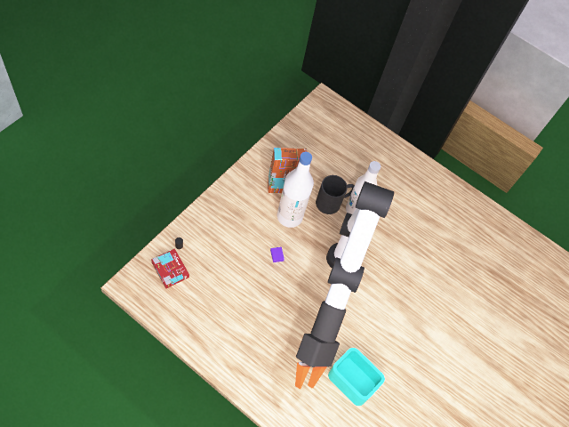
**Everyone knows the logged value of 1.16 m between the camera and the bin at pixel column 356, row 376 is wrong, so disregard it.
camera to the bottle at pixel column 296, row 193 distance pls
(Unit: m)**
The bottle at pixel column 296, row 193 sits 1.64 m from the camera.

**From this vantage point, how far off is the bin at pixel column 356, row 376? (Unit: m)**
The camera depth at the bin at pixel column 356, row 376 is 1.61 m.

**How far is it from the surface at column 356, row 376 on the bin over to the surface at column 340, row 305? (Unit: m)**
The vector from the surface at column 356, row 376 on the bin to the surface at column 340, row 305 has a length of 0.35 m.

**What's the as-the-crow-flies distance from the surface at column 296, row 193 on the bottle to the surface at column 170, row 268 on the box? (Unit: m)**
As the crow flies, the surface at column 296, row 193 on the bottle to the surface at column 170, row 268 on the box is 0.39 m.

